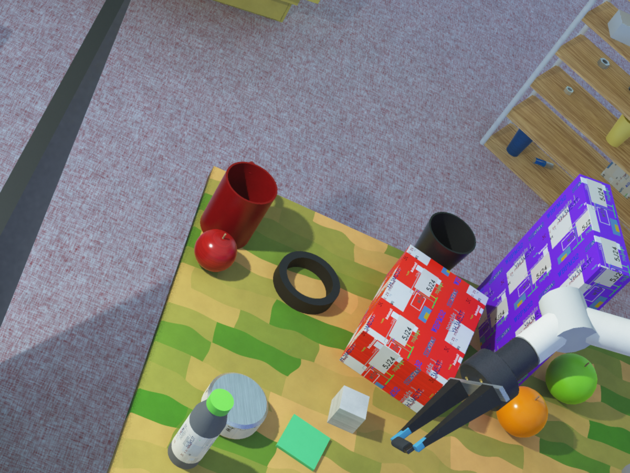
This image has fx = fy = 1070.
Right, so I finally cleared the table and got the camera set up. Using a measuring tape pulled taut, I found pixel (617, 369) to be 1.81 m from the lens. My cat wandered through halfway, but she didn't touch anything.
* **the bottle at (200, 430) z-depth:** 1.27 m
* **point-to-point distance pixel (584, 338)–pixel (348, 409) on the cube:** 0.34 m
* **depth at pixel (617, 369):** 1.81 m
